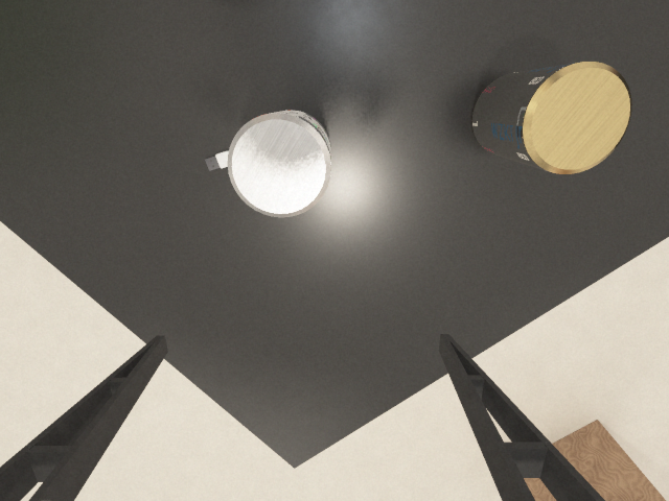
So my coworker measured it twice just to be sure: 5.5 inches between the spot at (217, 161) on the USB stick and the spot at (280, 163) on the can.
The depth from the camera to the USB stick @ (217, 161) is 16 inches.
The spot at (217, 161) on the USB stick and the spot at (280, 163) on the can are 5.5 inches apart.
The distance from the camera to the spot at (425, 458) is 67.3 inches.
